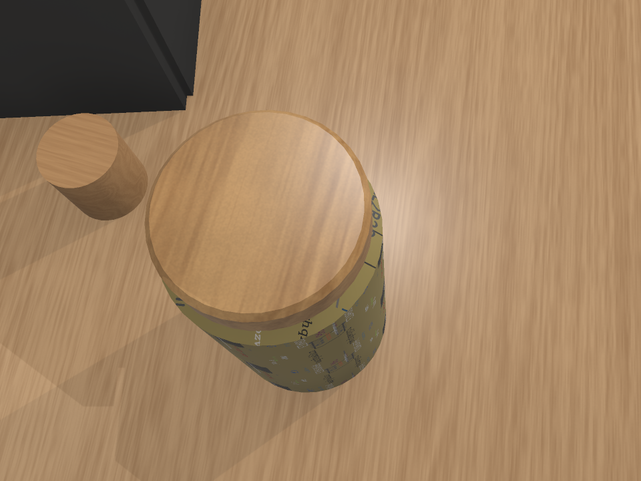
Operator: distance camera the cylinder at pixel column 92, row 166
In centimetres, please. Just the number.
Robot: 30.9
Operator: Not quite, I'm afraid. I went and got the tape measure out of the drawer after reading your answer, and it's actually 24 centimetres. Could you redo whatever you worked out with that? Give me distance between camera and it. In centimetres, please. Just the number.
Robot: 24
